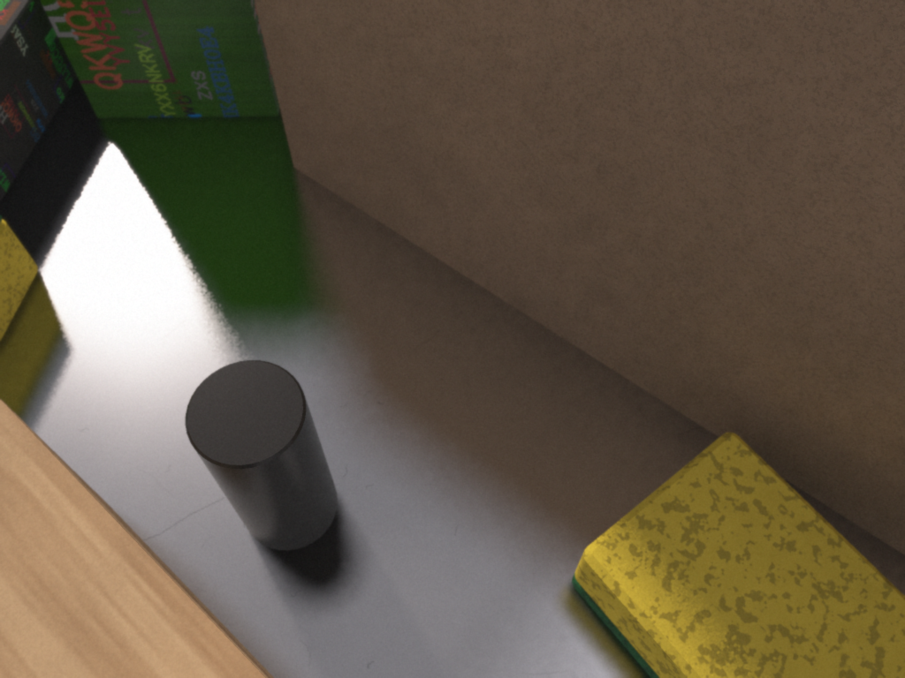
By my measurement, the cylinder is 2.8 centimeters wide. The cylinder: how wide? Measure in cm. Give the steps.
Physical size: about 2.8 cm (from the question)
There's nothing to calculate: the width is 2.8 cm.
